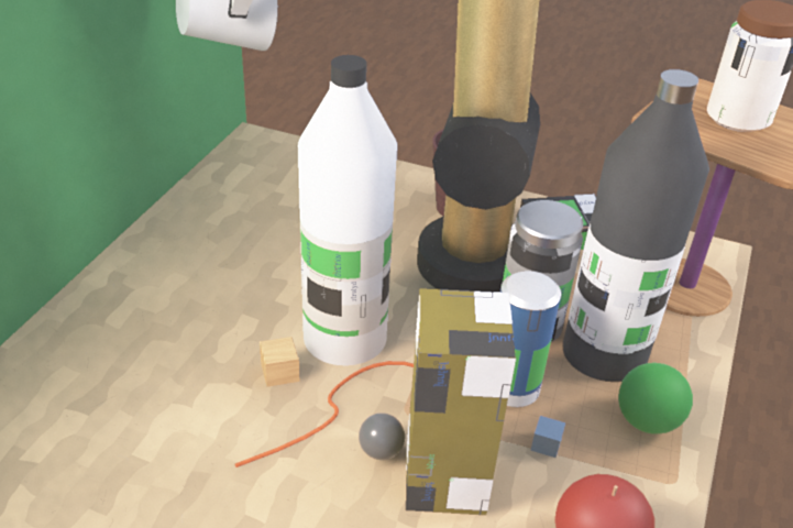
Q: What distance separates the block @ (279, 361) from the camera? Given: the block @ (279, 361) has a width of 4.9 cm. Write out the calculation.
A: Real span ≈ 4.9 cm, as given
Endpoints: (261, 364), (297, 358)
Apparent span = sqrt((297 - 261)^2 + (364 - 358)^2) = 36 px
Focal length ≈ 900 px
Depth = focal length * real span / apparent span = 900 * 4.9 / 36 = 122.5 cm
